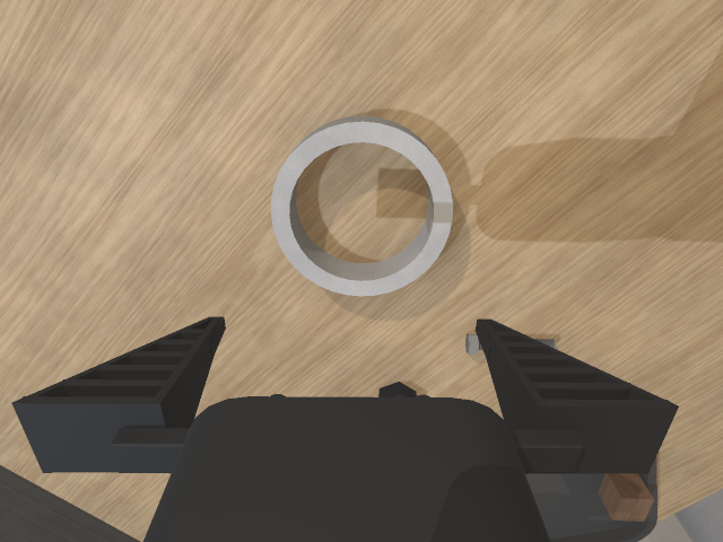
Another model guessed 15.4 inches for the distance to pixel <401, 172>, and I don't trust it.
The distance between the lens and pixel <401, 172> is 10.1 inches.
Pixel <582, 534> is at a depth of 14.9 inches.
